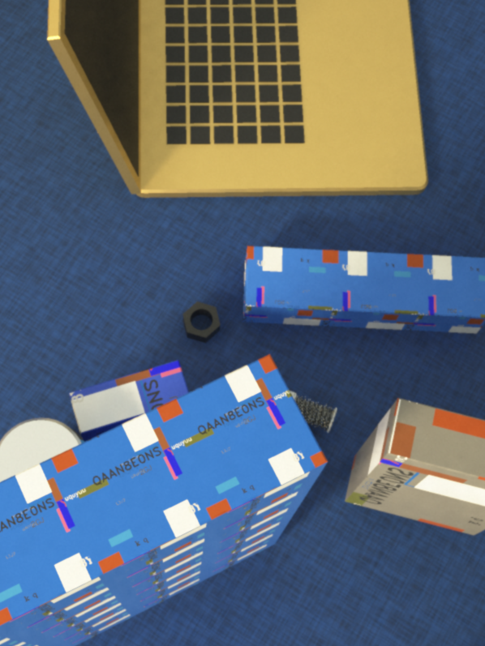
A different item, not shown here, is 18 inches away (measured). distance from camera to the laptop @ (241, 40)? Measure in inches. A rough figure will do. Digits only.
34
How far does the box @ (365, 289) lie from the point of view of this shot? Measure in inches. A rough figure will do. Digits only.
30
